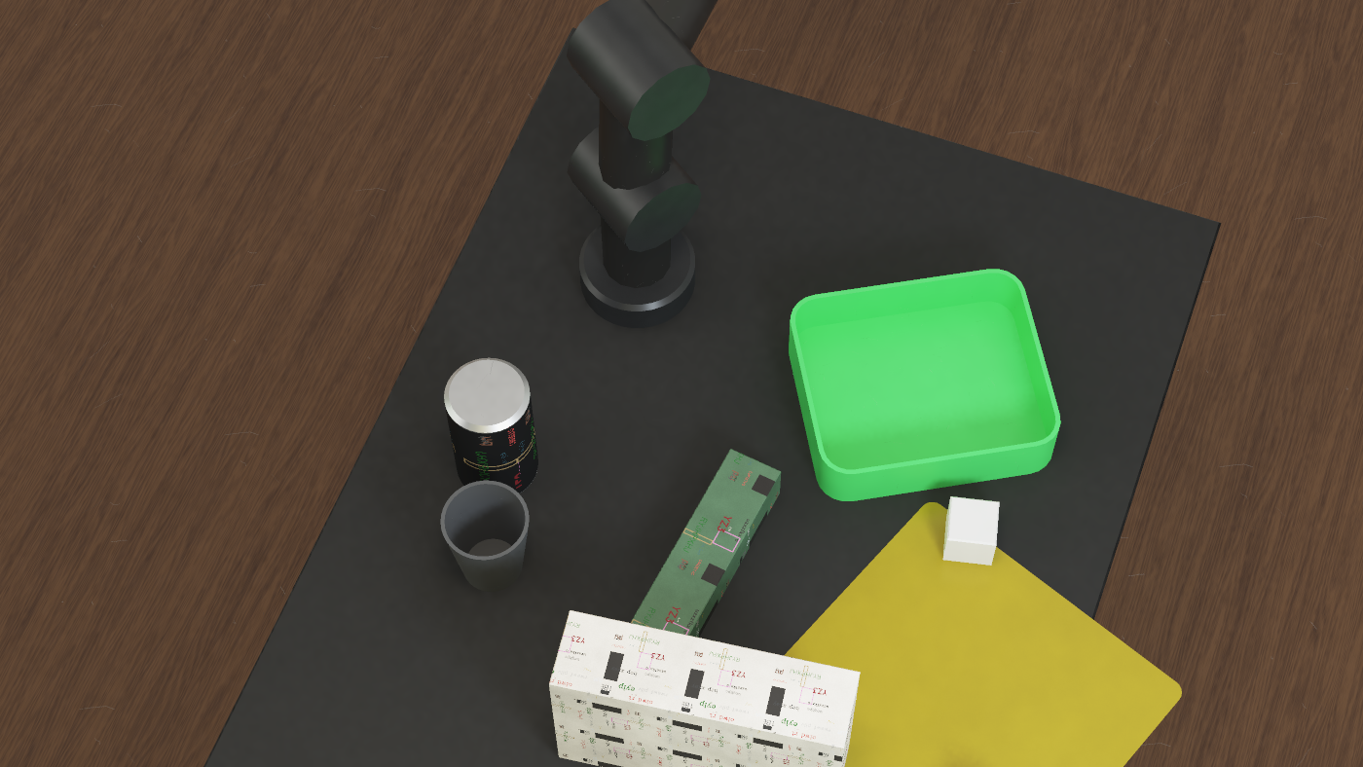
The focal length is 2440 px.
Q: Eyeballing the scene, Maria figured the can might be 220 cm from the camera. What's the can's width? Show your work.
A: Depth ≈ 187.2 cm
Opposite edges: (449, 431), (533, 421)
Size in the image = √((533 − 449)² + (431 − 421)²) = 85 px
Real size = depth × size in the image ÷ focal length = 187.2 × 85 ÷ 2440 = 6.5 cm
